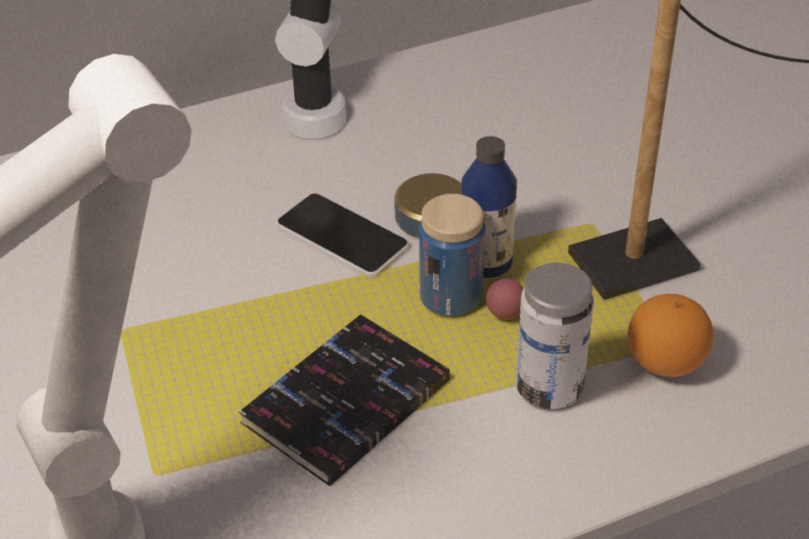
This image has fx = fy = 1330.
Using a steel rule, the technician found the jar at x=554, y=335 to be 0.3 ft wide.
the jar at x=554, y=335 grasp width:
0.3 ft
